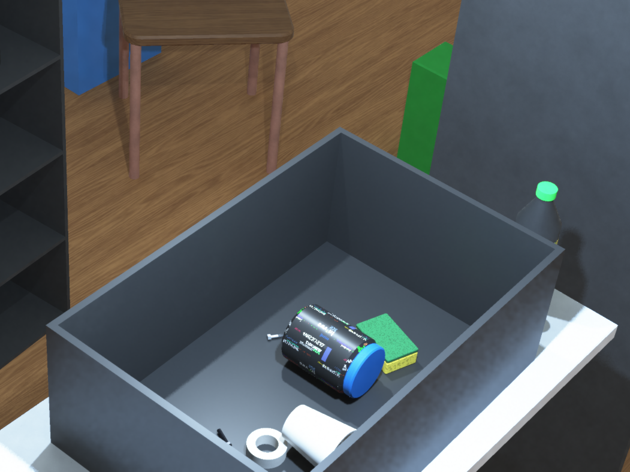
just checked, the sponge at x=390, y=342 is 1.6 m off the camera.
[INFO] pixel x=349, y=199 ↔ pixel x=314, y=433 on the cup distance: 0.35 m
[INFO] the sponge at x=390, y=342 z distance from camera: 1.6 m
